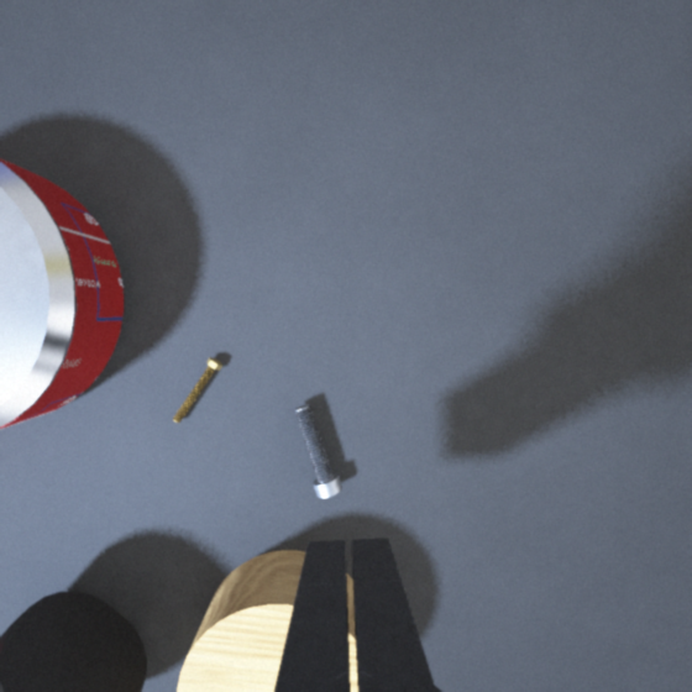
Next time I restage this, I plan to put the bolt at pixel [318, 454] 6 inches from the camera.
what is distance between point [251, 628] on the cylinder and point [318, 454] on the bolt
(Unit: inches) 2.1
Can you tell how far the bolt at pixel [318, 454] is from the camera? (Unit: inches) 5.6
